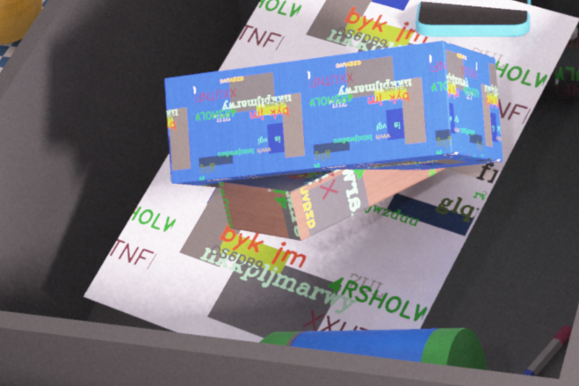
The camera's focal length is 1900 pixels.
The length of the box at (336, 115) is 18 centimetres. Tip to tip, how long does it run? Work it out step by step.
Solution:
Actual size ≈ 18.0 cm (from the question)
Answer: 18.0 cm
